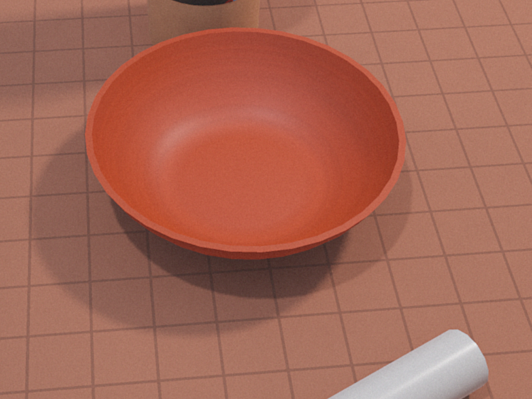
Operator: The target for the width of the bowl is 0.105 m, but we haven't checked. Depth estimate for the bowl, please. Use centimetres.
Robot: Looks like 49.8 centimetres.
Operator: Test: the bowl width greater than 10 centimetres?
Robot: yes
